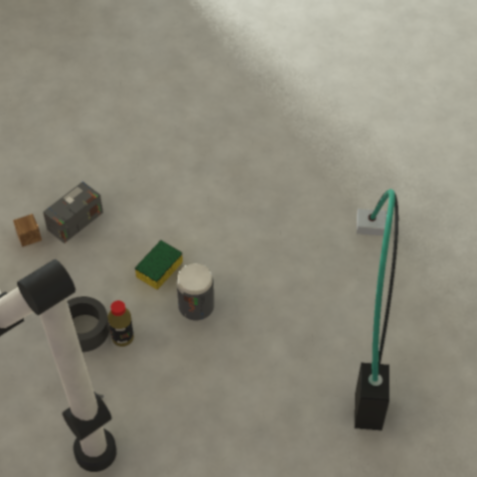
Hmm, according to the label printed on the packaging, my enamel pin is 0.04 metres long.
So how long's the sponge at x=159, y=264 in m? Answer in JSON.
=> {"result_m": 0.1}
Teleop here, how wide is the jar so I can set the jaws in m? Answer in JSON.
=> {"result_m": 0.07}
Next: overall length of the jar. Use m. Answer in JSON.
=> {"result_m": 0.12}
